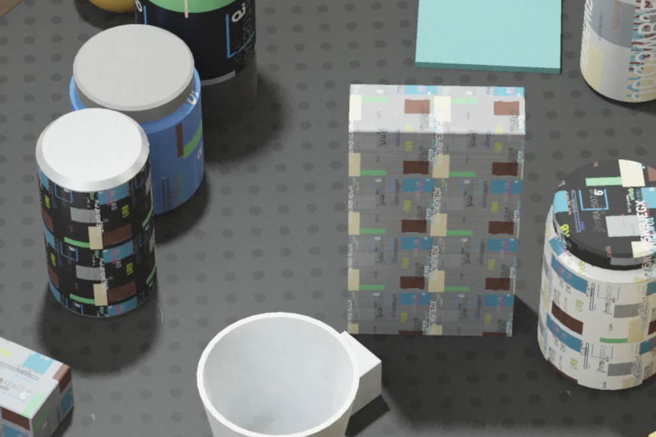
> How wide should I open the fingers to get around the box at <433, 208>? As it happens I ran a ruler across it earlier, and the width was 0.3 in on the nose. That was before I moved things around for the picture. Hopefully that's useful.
Roughly 0.3 ft. The 0.3 in figure must have the wrong number or unit.
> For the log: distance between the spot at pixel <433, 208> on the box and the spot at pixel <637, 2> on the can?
0.8 ft.
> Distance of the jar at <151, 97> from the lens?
6 ft.
